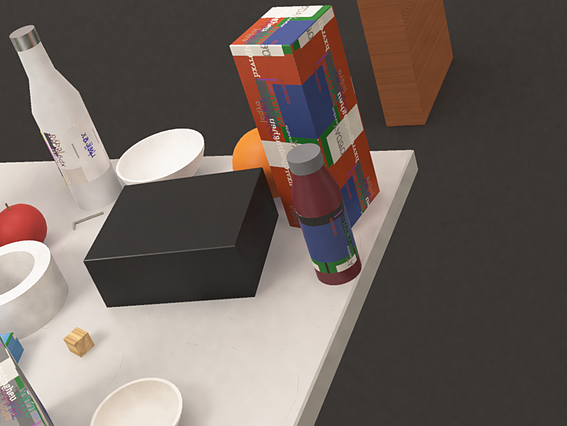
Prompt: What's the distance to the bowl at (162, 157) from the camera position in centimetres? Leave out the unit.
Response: 105.7

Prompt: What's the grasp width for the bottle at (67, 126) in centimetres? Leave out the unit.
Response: 5.8

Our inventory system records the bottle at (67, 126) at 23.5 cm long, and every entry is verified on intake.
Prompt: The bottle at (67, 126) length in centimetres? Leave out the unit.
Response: 23.5

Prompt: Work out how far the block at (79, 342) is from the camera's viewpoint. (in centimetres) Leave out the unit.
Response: 79.8

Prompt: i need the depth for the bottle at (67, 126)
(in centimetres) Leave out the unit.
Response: 96.6

